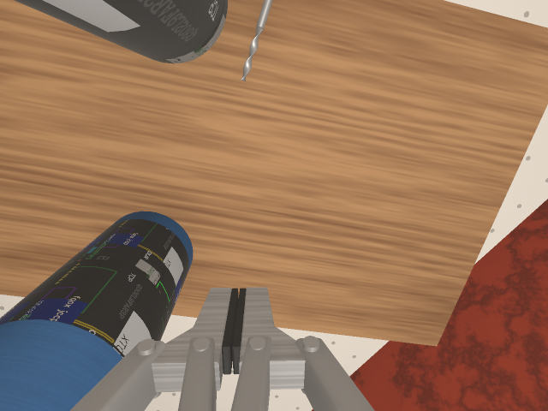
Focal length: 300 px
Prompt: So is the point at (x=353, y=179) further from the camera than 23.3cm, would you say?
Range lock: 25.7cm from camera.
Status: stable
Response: yes

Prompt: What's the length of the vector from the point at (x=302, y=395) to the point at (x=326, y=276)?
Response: 15.6cm

